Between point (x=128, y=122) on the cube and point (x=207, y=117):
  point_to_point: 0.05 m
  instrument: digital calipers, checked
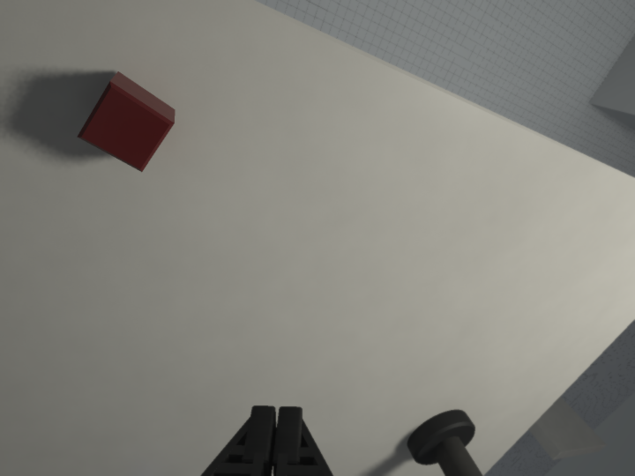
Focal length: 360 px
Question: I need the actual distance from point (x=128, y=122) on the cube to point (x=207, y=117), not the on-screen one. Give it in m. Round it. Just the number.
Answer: 0.05

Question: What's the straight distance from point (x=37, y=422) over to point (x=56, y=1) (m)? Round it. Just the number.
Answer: 0.31

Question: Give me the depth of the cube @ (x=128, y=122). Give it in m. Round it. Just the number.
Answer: 0.18

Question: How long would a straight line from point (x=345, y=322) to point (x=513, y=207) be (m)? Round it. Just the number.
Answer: 0.19

